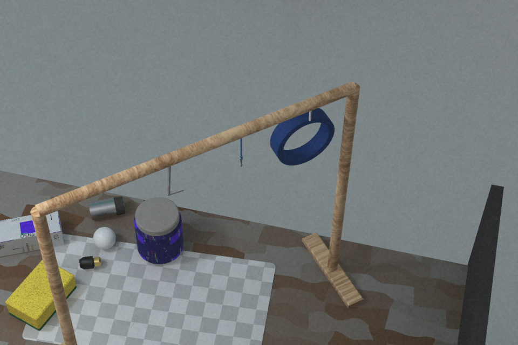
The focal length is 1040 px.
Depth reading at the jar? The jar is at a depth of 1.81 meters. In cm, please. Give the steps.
Depth ≈ 181.0 cm (as stated)
There's nothing to calculate: the depth is 181.0 cm.
